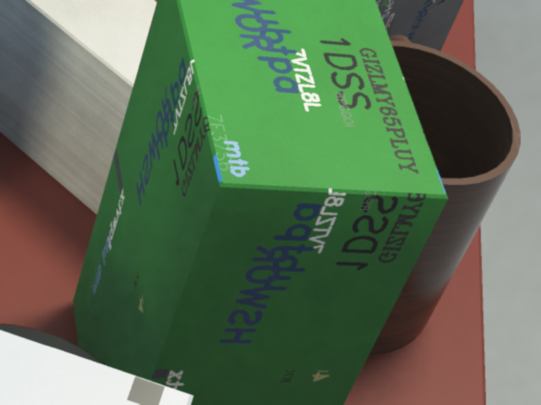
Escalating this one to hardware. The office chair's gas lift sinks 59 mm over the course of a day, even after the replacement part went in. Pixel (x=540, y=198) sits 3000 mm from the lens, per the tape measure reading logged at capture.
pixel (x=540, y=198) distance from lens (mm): 3000
